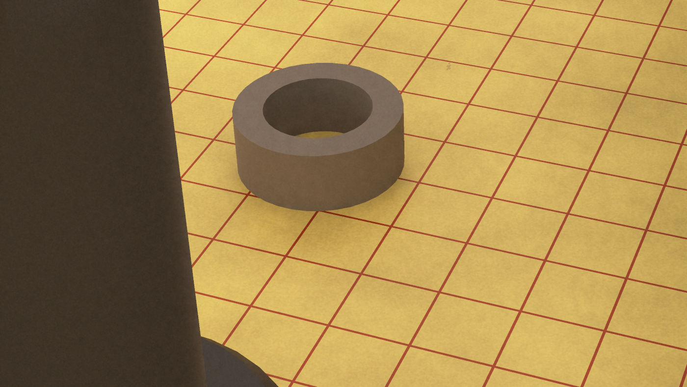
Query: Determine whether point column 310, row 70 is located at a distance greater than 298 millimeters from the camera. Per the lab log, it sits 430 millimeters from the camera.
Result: yes
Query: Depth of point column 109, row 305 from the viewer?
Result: about 242 millimeters
